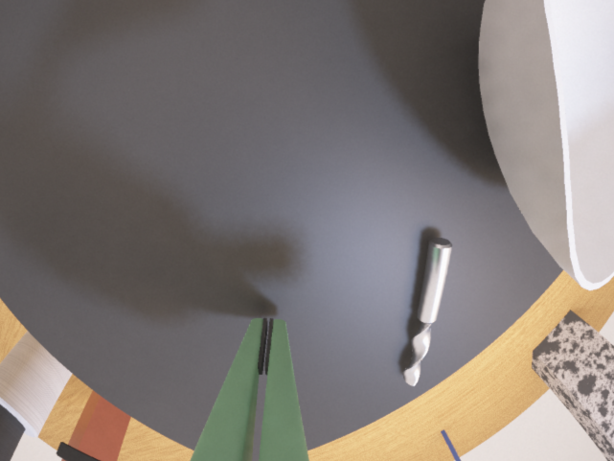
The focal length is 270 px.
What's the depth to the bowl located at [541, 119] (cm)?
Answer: 4.4
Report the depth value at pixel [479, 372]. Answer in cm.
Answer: 153.6
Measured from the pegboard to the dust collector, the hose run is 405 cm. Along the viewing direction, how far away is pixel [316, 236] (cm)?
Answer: 11.1
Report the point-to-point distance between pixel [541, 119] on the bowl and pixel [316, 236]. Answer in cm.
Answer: 9
